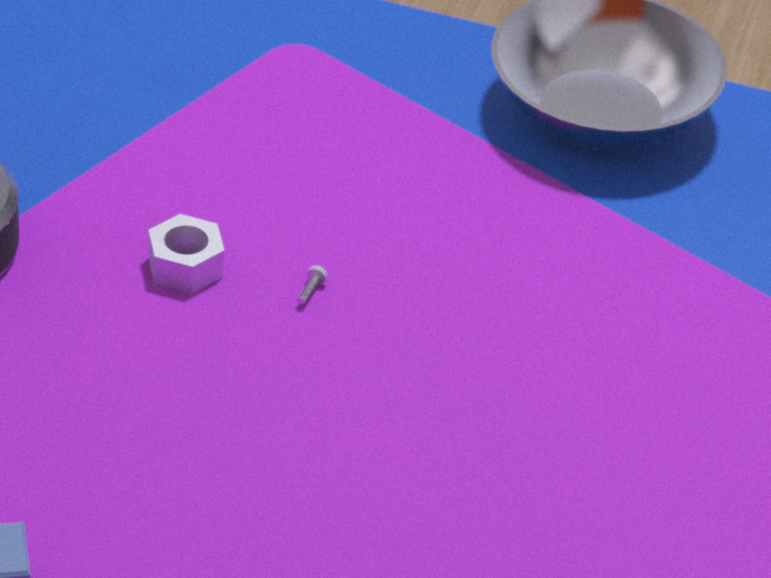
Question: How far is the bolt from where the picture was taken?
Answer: 117.1 cm

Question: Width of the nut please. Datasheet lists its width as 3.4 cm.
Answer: 3.4 cm

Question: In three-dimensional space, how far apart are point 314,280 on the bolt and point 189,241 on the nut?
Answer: 6.2 cm

